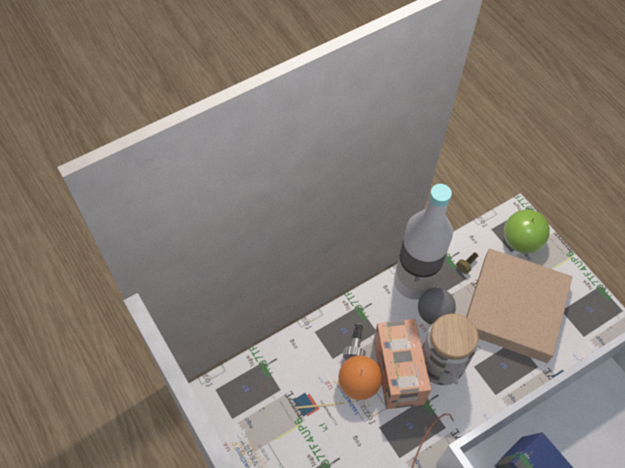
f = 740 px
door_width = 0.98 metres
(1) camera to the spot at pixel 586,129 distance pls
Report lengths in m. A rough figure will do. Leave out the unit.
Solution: 2.3
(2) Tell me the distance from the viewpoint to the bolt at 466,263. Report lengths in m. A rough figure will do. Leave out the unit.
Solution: 1.3
